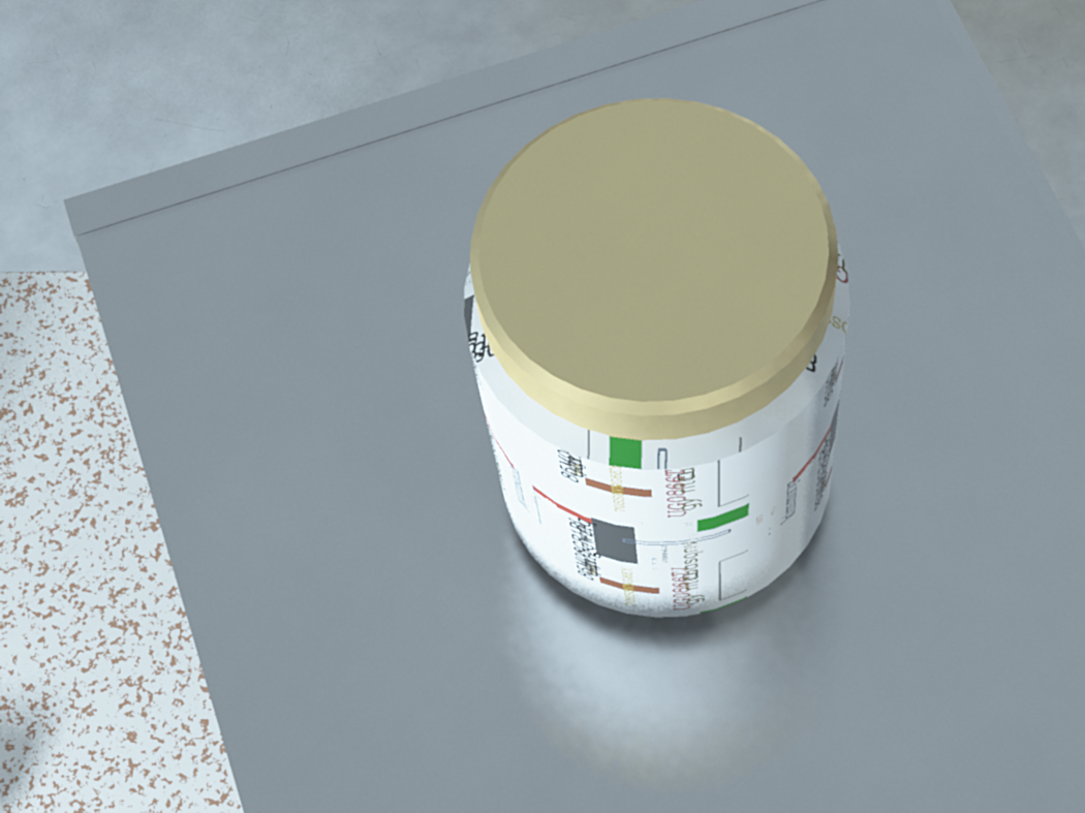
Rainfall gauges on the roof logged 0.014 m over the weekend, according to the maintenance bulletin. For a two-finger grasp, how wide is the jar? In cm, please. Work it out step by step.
Distance from the camera: about 43.3 cm
Edges: (468, 337), (841, 376)
Size in the image = sqrt((841 - 468)^2 + (376 - 337)^2) = 375 px
Focal length: about 2110 px
Physical size = distance from the camera * size in the image / focal length = 43.3 * 375 / 2110 = 7.7 cm
